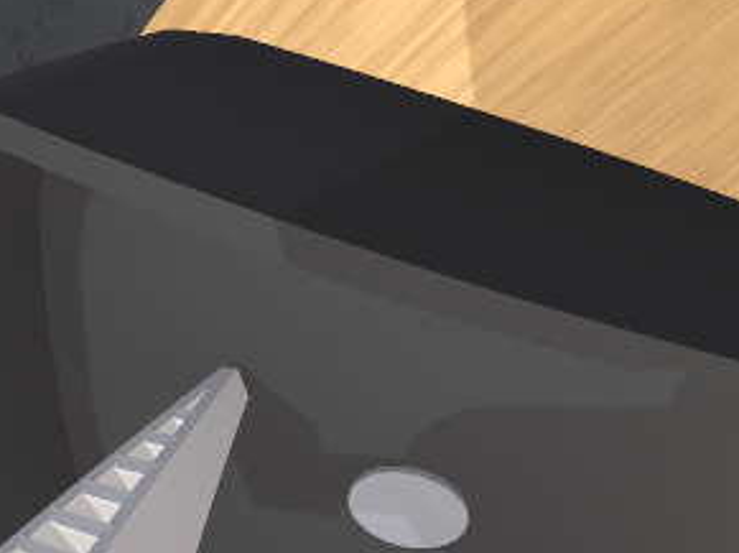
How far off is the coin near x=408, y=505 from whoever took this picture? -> 11.5 cm
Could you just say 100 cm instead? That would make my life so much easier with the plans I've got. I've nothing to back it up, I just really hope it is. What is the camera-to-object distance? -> 11.5 cm
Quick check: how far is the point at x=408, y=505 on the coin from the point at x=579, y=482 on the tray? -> 3.3 cm
